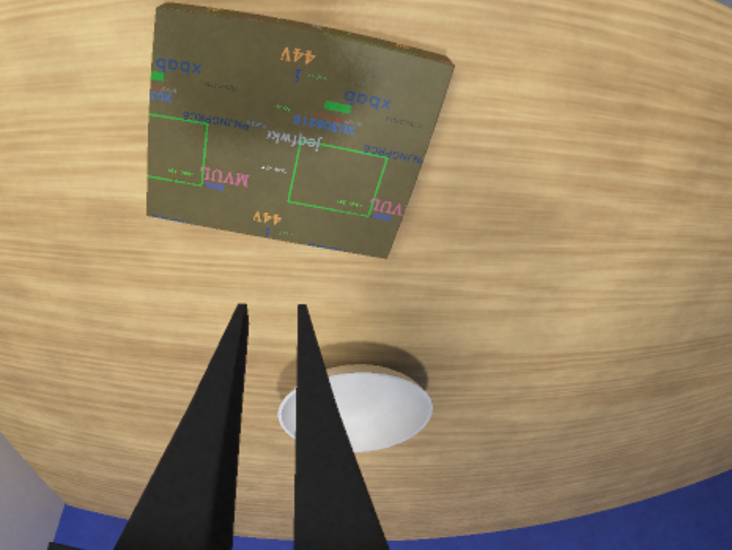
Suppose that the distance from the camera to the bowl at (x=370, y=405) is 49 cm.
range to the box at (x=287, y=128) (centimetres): 26
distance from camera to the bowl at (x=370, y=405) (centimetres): 49
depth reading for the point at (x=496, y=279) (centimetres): 39
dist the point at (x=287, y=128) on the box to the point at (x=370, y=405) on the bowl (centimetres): 33
